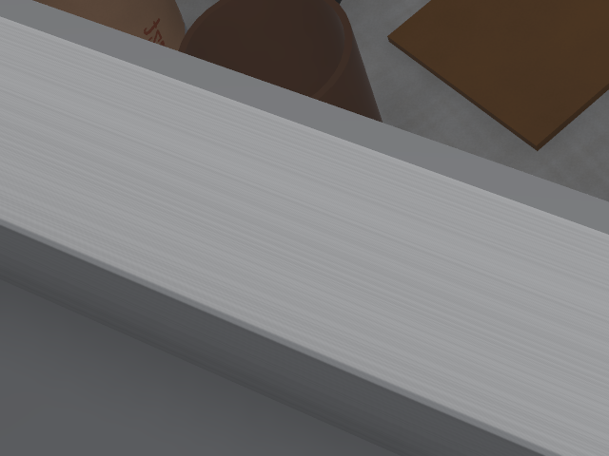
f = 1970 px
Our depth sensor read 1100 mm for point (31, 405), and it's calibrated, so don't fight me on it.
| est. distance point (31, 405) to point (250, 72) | 222 mm |
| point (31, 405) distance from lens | 1100 mm |
